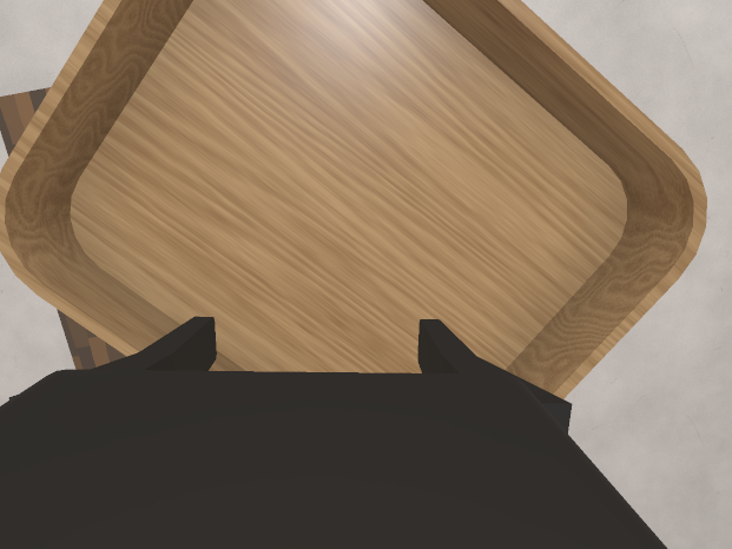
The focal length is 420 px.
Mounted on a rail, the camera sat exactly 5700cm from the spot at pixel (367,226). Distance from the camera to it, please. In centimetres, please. That 5700cm doesn't fit this picture. I'd estimate 25.7cm.
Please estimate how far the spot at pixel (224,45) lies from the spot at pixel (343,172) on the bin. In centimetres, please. 9.6cm
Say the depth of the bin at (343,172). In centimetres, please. 25cm
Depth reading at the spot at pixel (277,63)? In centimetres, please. 23.7cm
